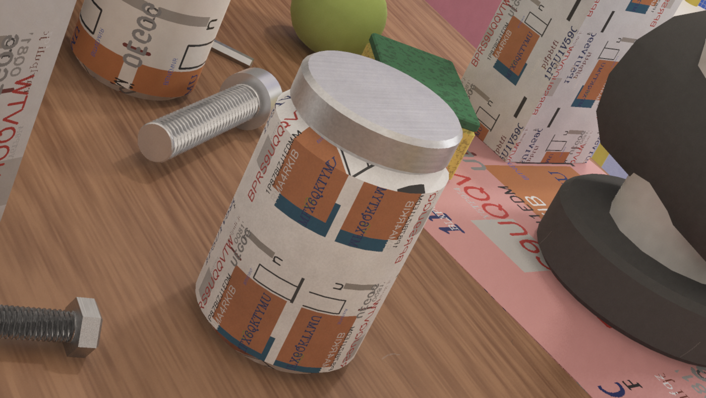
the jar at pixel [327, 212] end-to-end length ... 0.127 meters.
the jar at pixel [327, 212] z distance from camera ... 0.438 meters.
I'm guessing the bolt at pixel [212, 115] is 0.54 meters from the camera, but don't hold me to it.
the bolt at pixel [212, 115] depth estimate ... 0.592 meters.
